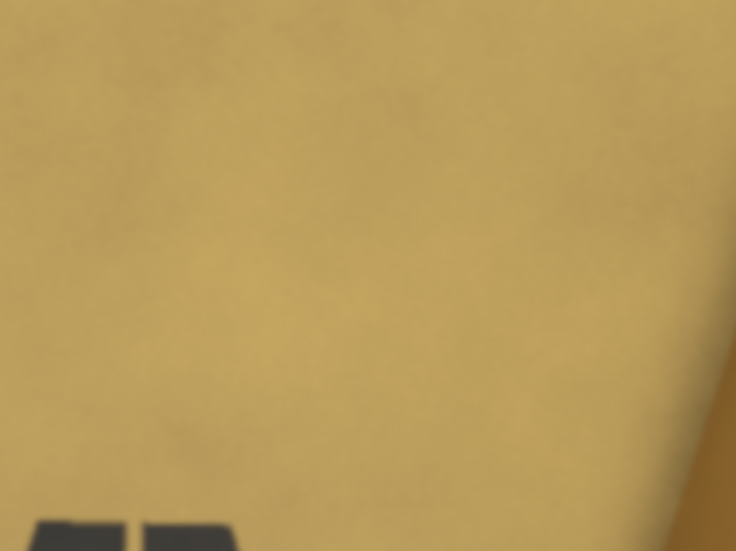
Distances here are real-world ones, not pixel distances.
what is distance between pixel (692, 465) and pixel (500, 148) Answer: 5.3cm
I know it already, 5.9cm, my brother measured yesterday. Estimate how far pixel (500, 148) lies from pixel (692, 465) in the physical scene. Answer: 5.9cm
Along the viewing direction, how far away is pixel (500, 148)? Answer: 21.9cm
